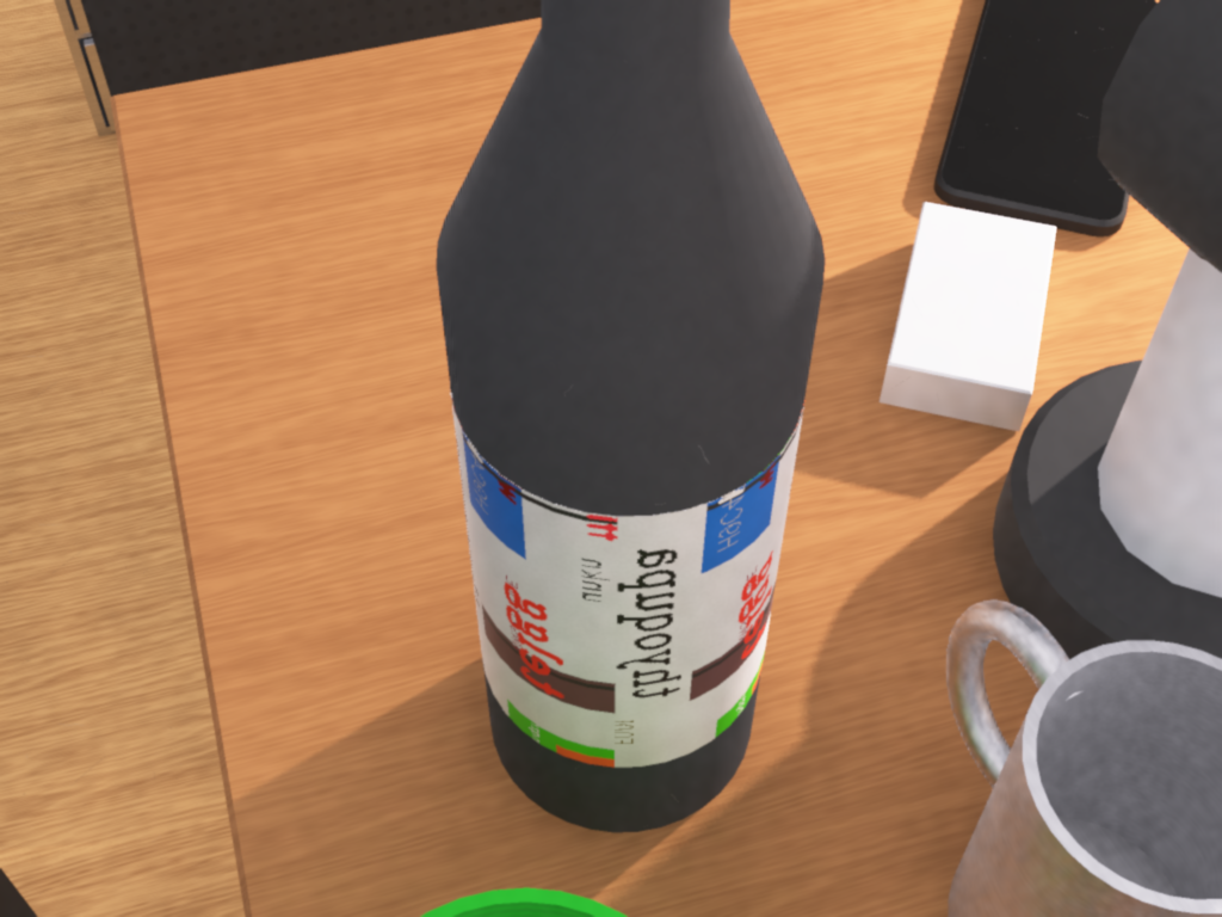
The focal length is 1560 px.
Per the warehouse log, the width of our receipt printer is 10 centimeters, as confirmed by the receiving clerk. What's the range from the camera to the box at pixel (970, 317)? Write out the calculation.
Actual span ~ 4.6 cm
Opposite edges: (901, 300), (1040, 330)
Span in pixels = sqrt((1040 - 901)**2 + (330 - 300)**2) = 142 px
Depth = focal length * actual span / span in pixels = 1560 * 4.6 / 142 = 50.5 cm
